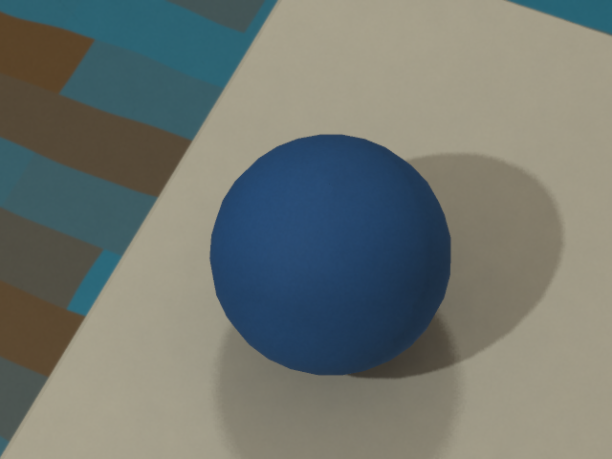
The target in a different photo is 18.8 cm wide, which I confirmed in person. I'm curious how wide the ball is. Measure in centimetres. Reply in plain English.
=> The true width of the ball is 6.5 cm.
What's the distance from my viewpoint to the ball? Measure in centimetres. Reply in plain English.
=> The range from the camera to the ball is 50.3 cm.
